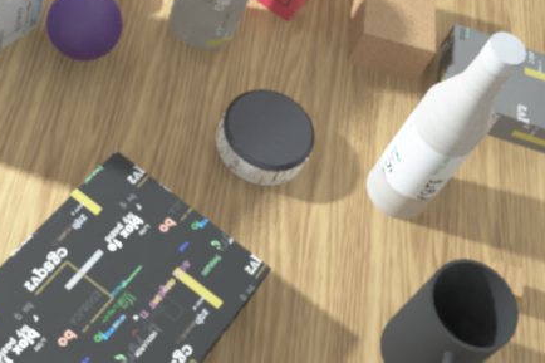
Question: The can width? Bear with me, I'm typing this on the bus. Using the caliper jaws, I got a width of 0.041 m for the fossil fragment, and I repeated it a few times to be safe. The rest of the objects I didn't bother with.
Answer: Looks like 0.082 m.

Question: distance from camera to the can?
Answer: 0.909 m from the camera.

